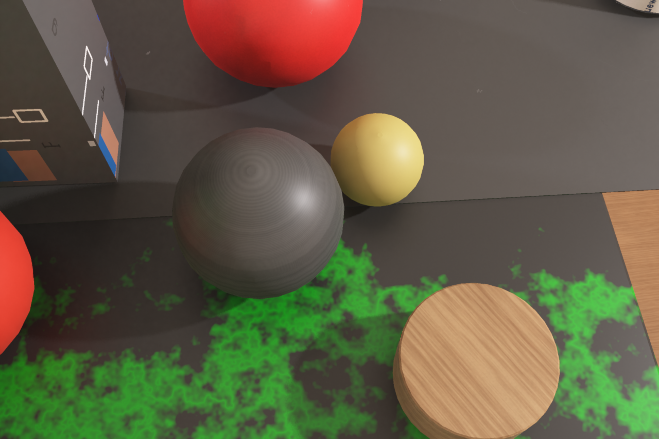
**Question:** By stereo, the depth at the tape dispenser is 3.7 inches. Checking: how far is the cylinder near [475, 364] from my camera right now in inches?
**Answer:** 10.5 inches

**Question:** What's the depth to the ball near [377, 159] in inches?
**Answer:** 11.5 inches

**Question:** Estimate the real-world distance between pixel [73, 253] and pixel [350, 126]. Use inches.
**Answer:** 5.2 inches

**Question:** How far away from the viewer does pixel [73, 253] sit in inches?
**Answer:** 12.4 inches

